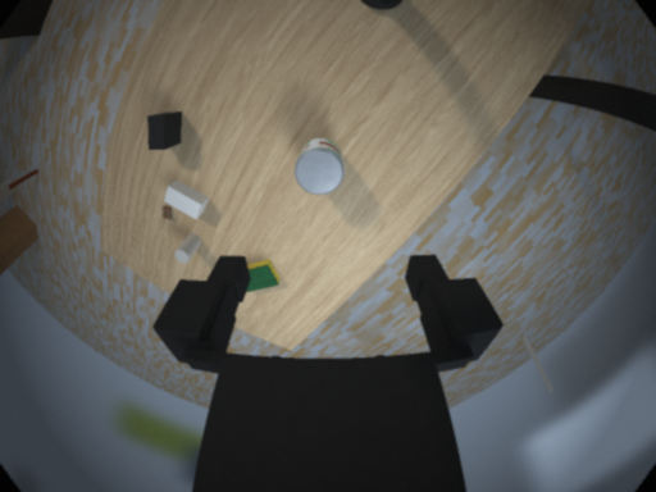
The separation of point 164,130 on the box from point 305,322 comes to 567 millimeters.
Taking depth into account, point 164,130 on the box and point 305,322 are 567 millimeters apart.
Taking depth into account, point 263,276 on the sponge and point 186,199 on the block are 233 millimeters apart.
